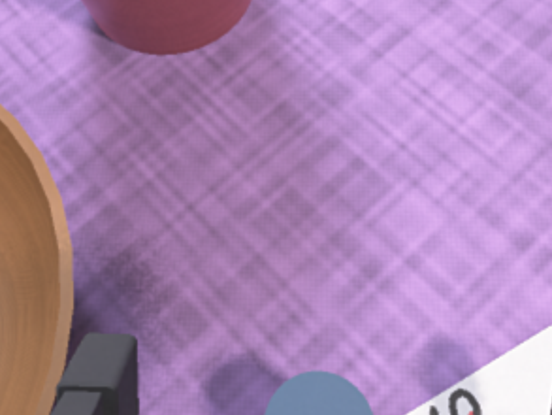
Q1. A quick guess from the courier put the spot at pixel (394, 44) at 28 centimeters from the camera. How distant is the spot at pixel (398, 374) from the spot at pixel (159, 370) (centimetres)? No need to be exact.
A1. 7 centimeters.

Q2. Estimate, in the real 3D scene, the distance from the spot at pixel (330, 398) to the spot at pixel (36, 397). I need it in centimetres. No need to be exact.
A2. 7 centimeters.

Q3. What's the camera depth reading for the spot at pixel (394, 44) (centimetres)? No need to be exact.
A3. 21 centimeters.

